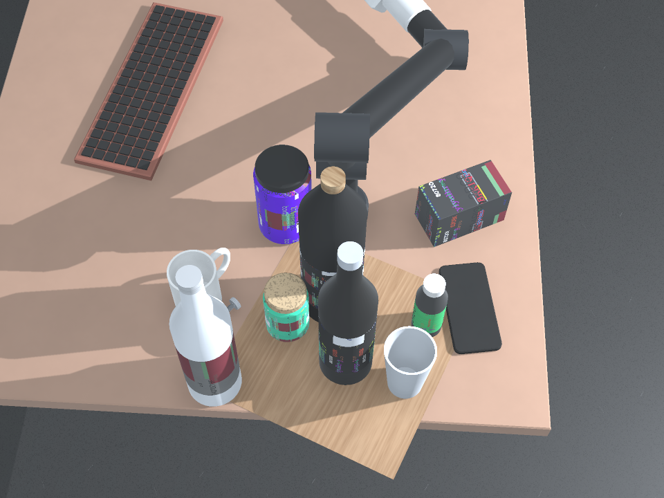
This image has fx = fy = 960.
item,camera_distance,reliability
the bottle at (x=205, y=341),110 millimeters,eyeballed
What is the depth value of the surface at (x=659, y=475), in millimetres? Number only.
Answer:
2114
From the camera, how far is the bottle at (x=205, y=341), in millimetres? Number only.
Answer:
1168
